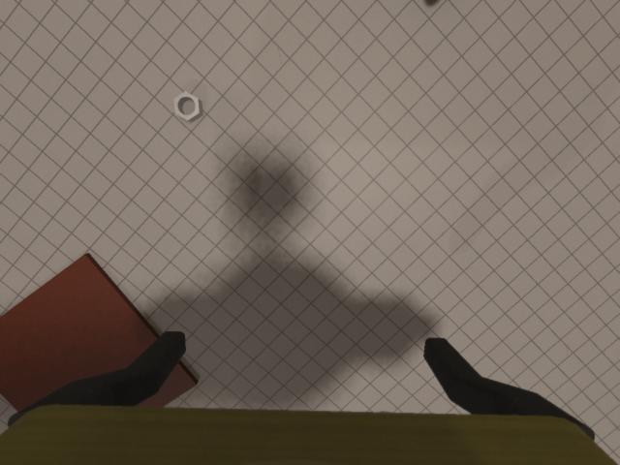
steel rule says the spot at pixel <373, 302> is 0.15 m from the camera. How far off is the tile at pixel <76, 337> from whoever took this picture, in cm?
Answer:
14.8 centimetres.
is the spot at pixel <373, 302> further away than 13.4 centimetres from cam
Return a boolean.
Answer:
true
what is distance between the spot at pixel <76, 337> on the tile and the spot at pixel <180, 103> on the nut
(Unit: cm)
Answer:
Straight line: 11.9 centimetres.
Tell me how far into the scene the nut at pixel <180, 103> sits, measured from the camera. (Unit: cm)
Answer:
That's 13.1 centimetres.
